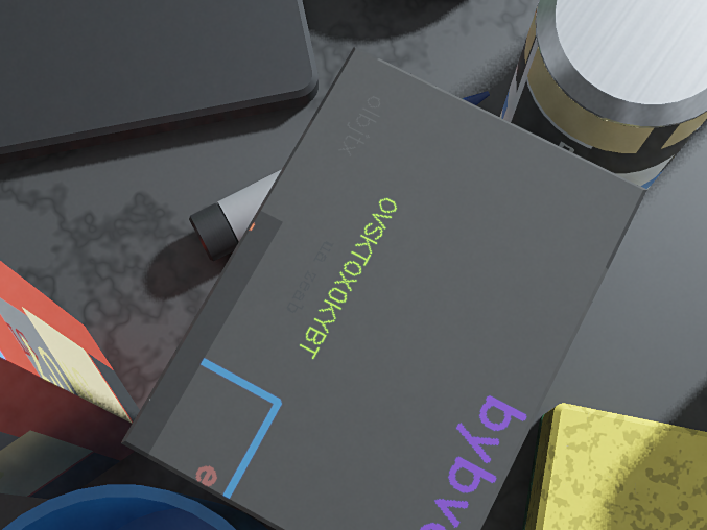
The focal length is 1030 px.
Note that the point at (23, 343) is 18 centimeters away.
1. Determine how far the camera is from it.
18 centimeters
